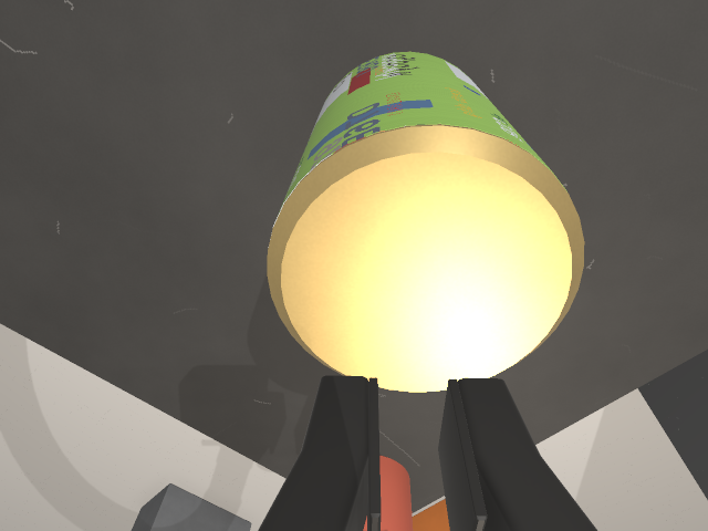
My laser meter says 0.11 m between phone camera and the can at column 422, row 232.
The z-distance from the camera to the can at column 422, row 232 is 0.11 m.
